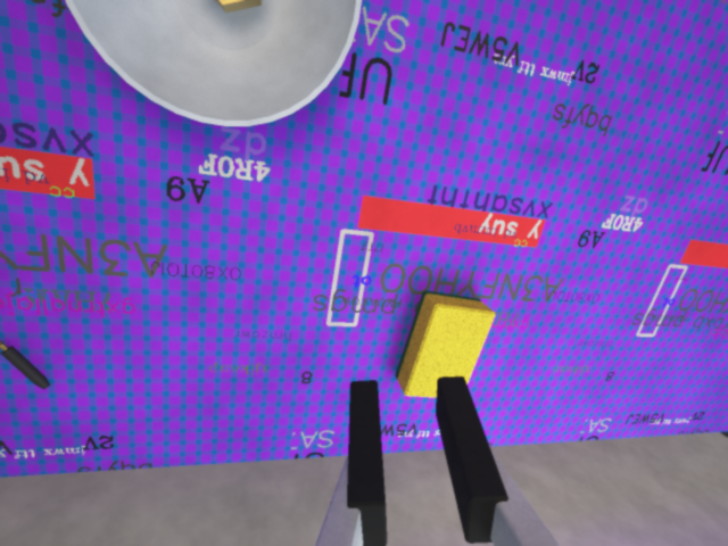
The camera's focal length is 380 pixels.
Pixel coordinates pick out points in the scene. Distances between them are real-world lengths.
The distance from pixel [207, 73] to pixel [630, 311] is 466 mm.
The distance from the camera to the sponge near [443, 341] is 341 mm.
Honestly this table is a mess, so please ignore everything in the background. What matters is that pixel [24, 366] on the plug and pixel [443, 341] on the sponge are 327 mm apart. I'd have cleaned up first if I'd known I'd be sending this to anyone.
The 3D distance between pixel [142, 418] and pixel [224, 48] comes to 301 mm.
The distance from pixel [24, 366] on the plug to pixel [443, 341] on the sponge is 327 mm.
